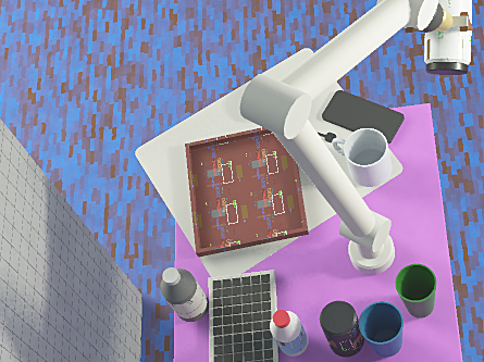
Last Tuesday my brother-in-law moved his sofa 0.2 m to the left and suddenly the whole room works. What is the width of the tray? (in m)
0.22

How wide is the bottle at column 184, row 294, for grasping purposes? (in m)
0.06

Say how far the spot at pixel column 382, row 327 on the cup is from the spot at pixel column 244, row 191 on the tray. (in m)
0.41

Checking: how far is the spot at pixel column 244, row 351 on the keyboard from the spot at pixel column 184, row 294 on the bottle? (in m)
0.16

